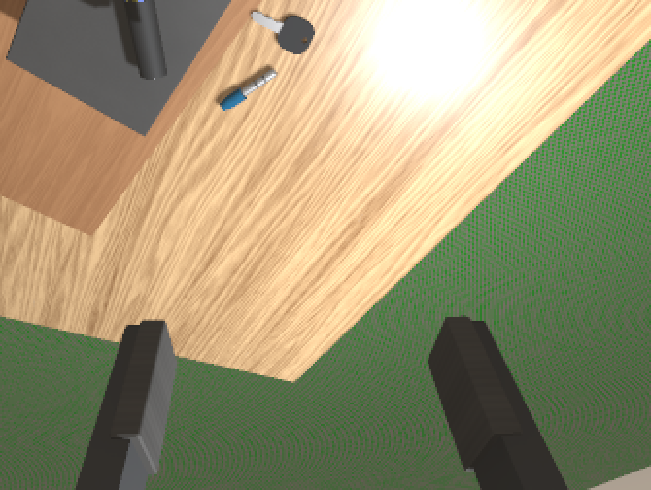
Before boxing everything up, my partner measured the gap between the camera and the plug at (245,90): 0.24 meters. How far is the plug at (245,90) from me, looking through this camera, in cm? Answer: It's 24cm away.
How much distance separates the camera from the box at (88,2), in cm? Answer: The camera is 14.2cm from the box at (88,2).
